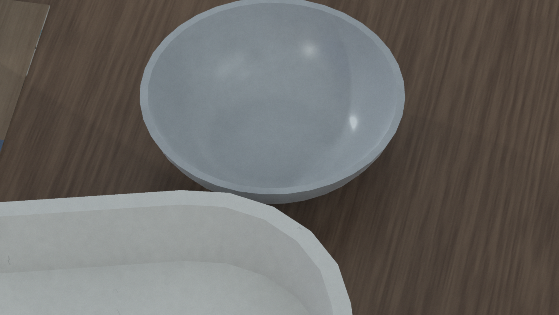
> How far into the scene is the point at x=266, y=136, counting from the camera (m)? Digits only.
0.824
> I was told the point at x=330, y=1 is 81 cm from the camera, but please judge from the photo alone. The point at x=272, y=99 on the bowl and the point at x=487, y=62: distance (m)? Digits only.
0.091
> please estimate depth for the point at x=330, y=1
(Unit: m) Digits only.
0.878
